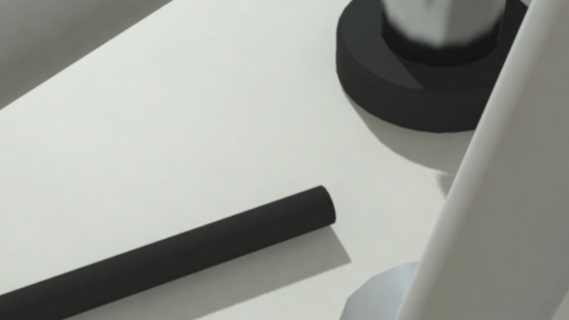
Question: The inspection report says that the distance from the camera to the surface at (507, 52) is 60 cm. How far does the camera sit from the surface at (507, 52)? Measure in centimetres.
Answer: 60 cm

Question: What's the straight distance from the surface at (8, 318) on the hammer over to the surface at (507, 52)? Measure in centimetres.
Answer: approximately 28.4 cm

